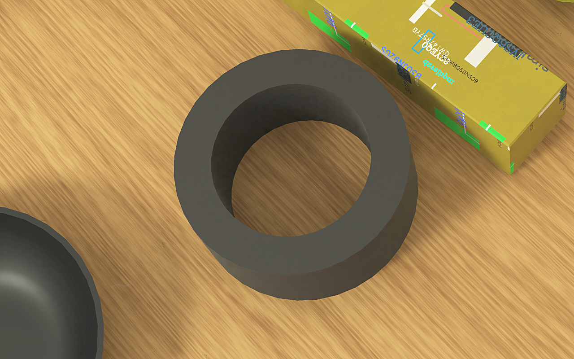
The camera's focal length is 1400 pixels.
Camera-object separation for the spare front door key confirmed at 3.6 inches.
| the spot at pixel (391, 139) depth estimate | 25.6 inches. |
